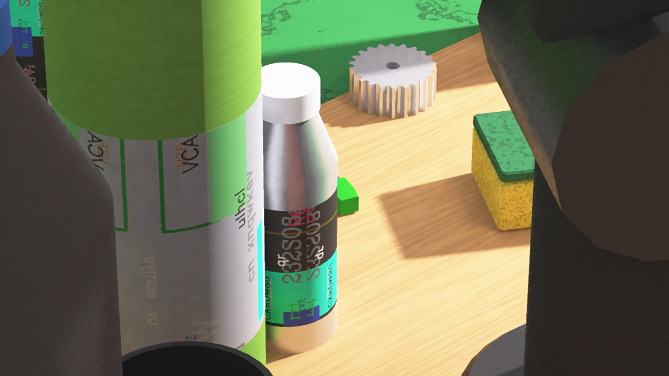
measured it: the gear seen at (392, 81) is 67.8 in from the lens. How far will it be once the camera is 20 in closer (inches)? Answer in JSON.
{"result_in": 47.8}
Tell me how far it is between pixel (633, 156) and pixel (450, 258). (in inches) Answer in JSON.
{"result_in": 14.7}
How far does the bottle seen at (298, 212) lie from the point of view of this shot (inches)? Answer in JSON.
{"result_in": 57.3}
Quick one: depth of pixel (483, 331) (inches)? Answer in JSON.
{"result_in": 60.2}
